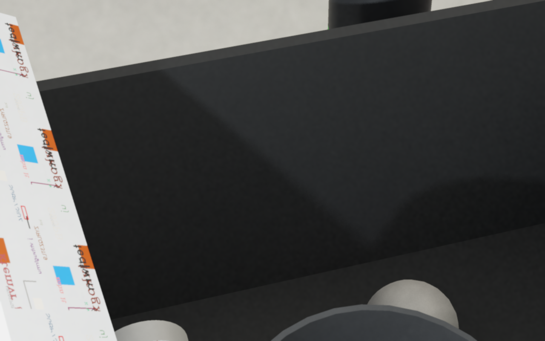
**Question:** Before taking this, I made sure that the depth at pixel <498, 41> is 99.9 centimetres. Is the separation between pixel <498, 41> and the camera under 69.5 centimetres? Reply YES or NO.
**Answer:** NO.

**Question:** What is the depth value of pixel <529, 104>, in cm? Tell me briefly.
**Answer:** 106.2 centimetres from the camera.

